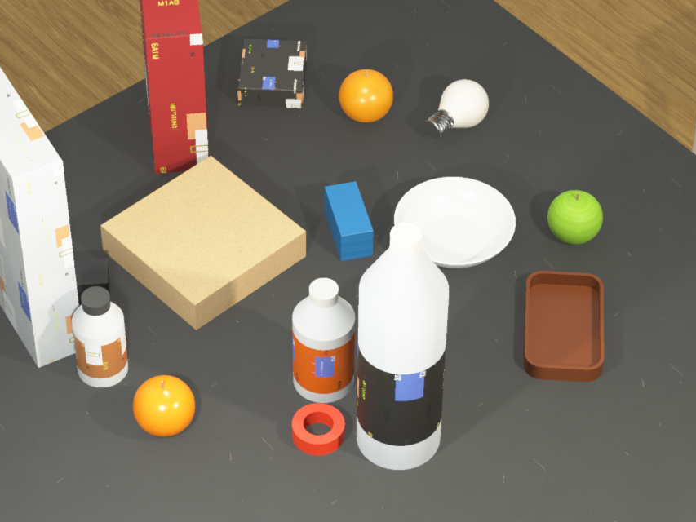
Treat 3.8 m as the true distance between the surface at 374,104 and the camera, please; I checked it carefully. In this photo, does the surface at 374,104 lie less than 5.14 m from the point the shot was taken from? Yes.
